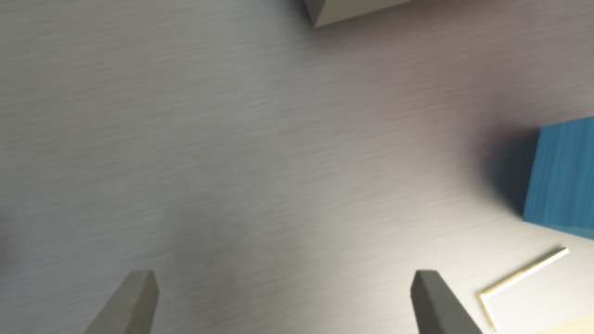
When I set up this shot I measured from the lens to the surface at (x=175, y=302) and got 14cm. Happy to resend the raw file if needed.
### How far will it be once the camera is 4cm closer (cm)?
10

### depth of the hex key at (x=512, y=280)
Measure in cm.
15.4

